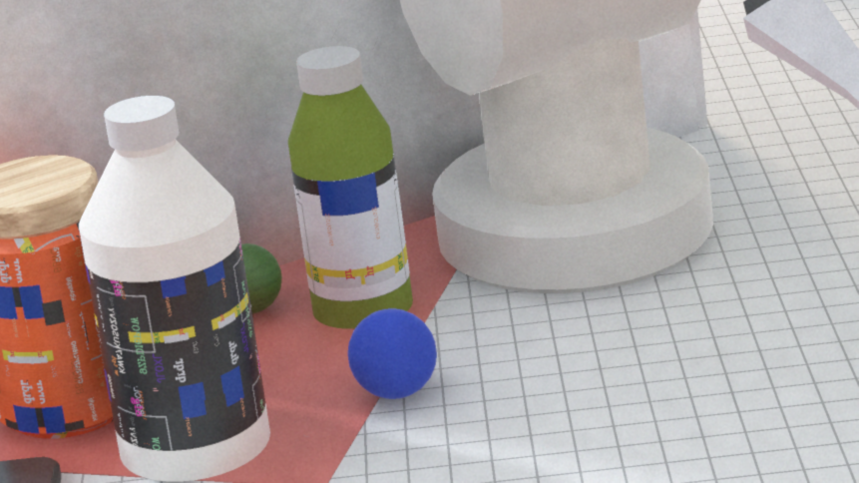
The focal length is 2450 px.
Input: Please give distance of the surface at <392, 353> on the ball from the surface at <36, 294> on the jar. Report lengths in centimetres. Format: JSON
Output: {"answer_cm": 15.8}
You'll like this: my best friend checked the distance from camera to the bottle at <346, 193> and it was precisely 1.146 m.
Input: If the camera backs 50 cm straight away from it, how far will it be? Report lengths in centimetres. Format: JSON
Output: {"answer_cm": 164.6}
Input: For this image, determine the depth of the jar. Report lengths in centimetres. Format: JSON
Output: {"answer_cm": 107.7}
